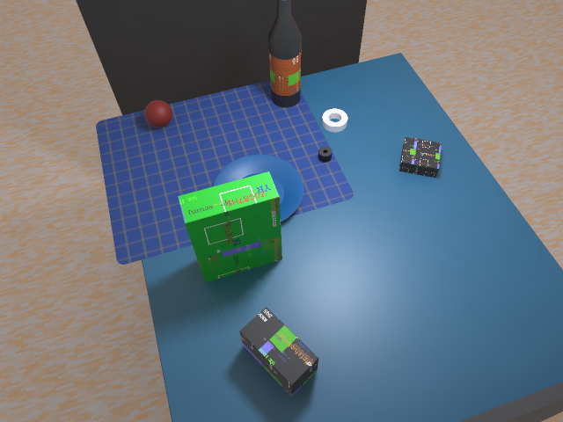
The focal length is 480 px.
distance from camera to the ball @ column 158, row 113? 1154 millimetres.
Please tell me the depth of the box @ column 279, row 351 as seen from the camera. 803 millimetres.
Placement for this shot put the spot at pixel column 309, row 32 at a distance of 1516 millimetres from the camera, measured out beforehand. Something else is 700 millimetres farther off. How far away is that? 2216 millimetres.
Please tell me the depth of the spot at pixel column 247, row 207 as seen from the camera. 799 millimetres.
